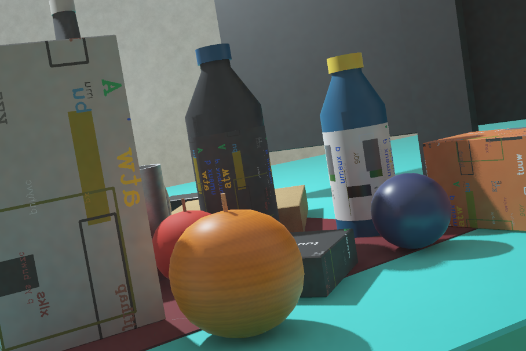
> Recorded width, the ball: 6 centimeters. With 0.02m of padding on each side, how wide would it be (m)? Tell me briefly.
Going by the figure you gave, it's 0.1m.
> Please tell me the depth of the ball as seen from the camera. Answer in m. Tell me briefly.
Depth: 0.468m.
